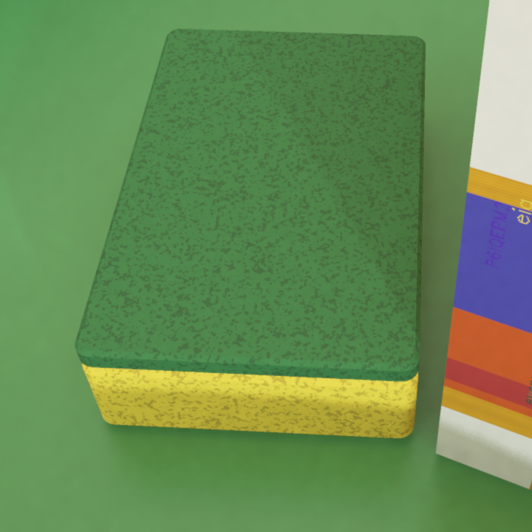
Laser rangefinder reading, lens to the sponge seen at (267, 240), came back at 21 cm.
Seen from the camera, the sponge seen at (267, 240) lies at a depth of 21 cm.
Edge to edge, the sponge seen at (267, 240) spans 6.9 cm.
